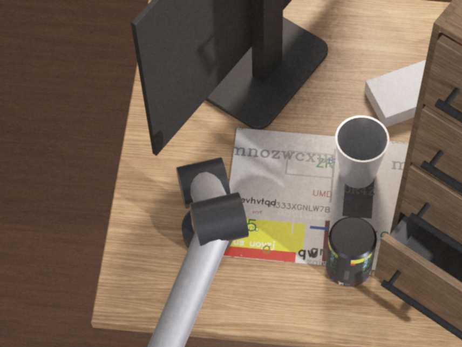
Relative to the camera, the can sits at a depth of 1.83 metres.
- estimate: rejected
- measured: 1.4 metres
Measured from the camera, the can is 1.4 metres away.
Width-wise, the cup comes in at 0.07 metres.
